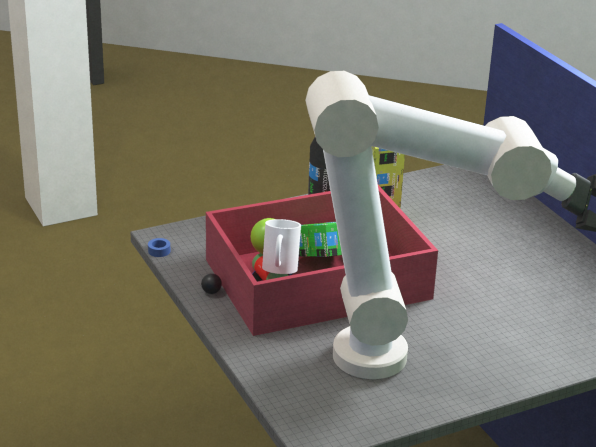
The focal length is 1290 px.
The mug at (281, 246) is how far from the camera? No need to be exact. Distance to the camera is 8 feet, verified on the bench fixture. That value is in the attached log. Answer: 8 feet
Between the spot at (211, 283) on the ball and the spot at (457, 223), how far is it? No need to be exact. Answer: approximately 2 feet
